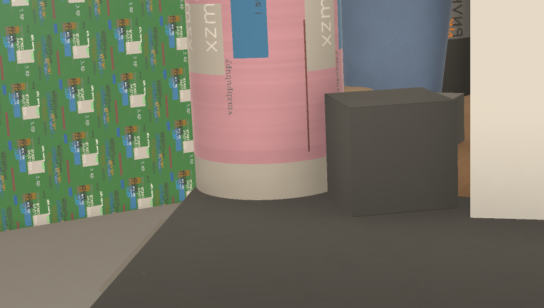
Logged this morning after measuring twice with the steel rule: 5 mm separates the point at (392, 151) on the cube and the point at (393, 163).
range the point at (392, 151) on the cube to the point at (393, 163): 5 mm
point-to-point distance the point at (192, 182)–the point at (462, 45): 3663 mm
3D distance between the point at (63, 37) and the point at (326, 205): 3660 mm
